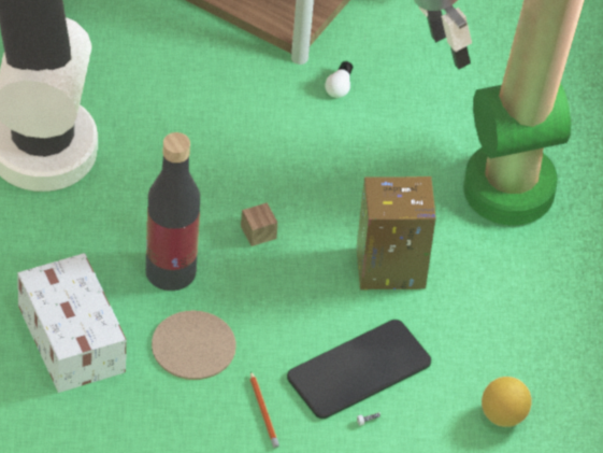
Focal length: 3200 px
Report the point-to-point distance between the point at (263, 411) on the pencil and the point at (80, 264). 0.9 feet
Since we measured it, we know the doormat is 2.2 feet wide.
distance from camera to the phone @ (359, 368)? 12.1 feet
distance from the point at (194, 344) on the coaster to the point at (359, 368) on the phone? 0.6 feet
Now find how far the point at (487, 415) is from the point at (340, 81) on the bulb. 1.7 feet
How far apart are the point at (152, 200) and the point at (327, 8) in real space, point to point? 1.6 feet
